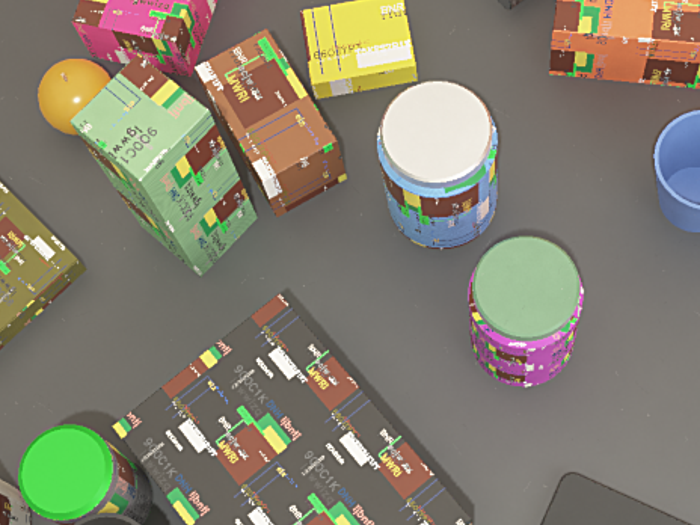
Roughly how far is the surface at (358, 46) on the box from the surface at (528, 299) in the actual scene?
~31 cm.
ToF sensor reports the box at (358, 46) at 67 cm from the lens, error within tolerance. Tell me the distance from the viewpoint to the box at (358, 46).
67 cm.
